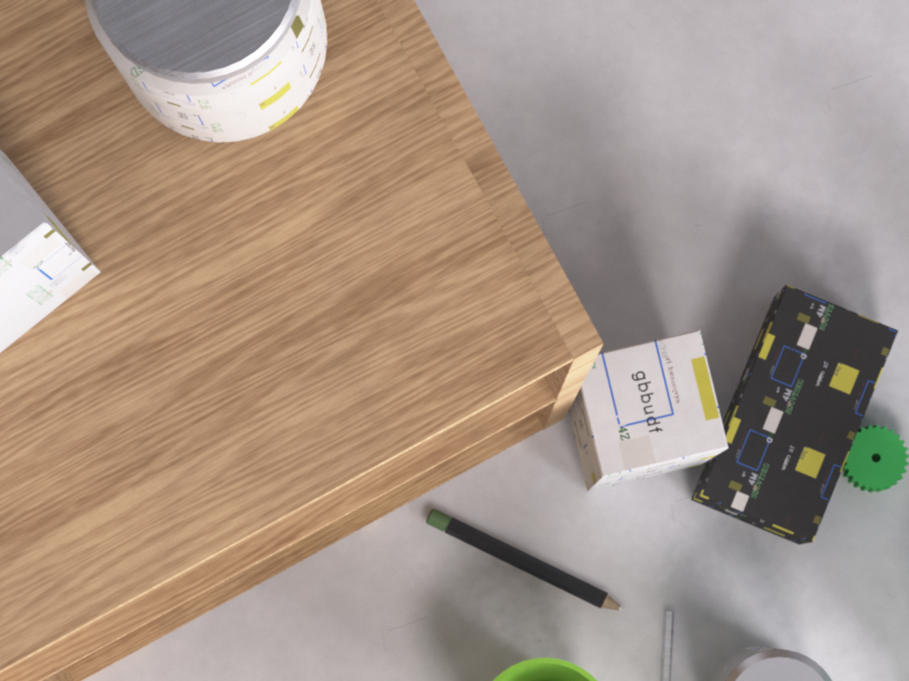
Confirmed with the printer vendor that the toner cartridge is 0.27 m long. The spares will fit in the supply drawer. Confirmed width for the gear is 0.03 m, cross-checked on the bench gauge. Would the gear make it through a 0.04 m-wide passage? yes
